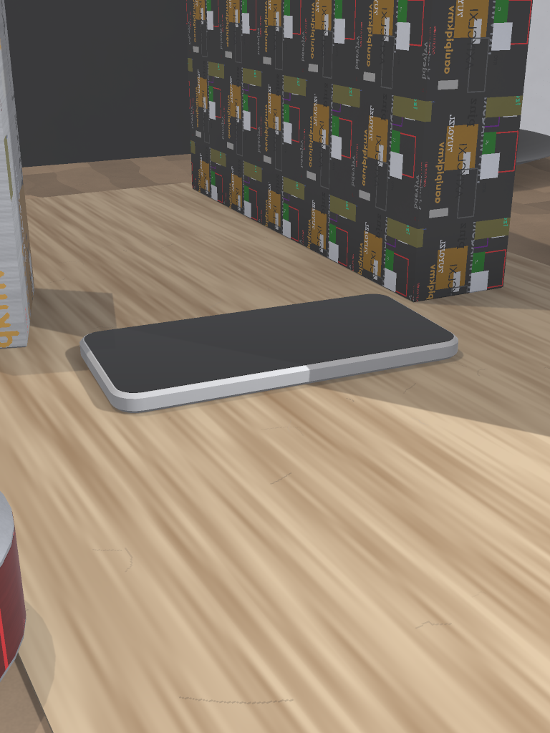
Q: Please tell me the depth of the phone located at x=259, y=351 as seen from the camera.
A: Approximately 14.7 inches
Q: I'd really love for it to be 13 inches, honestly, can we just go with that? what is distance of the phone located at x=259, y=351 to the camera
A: Approximately 14.7 inches
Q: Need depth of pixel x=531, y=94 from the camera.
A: Approximately 136.2 inches
